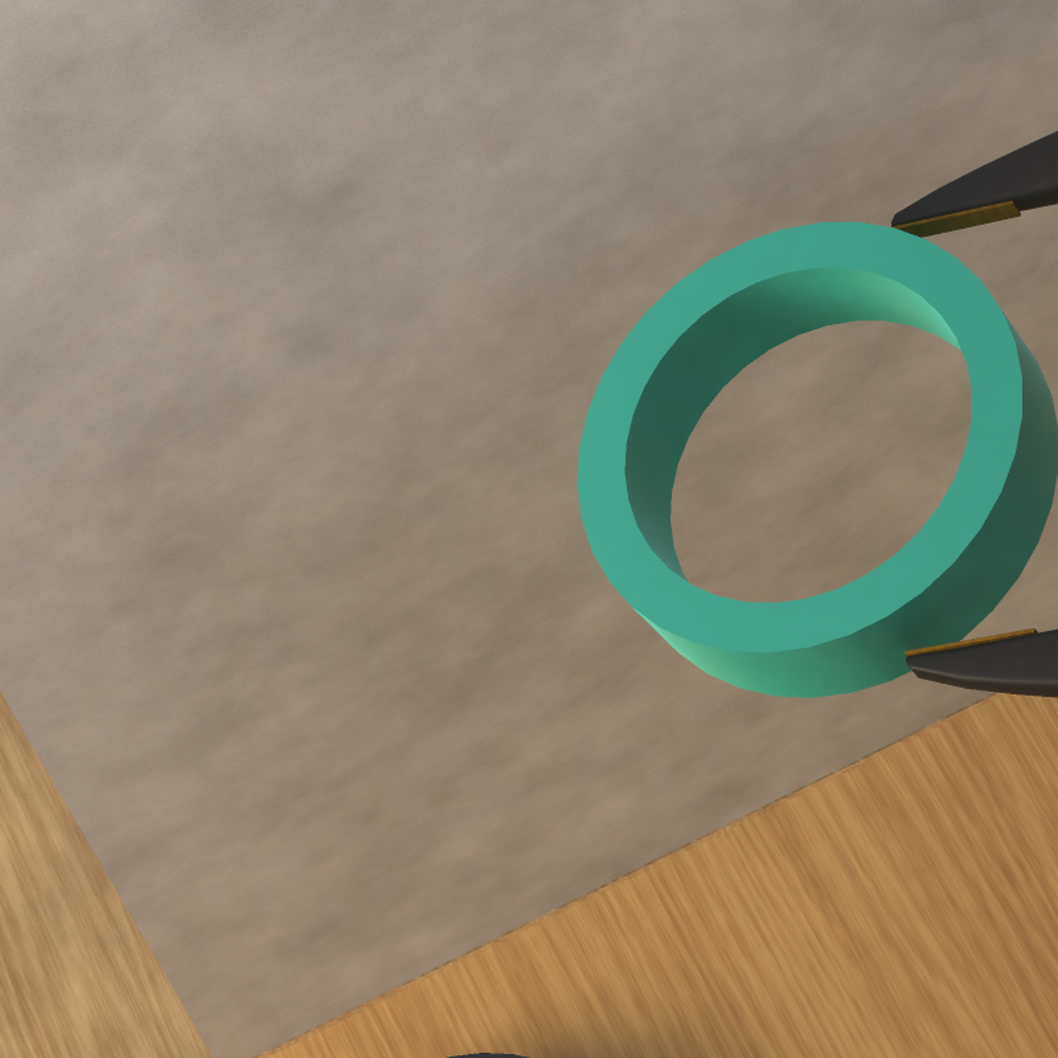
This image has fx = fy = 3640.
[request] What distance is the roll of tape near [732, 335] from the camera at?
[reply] 0.77m.
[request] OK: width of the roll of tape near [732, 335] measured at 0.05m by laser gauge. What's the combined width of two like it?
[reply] 0.1m.
